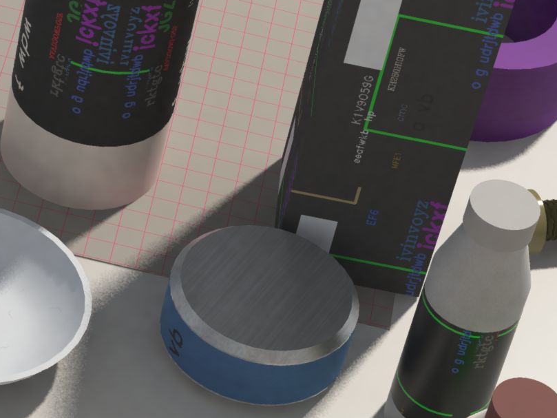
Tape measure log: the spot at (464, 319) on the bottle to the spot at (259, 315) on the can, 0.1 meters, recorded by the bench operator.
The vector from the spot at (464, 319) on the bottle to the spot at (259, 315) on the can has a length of 0.1 meters.
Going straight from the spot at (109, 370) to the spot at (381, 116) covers 0.16 meters.
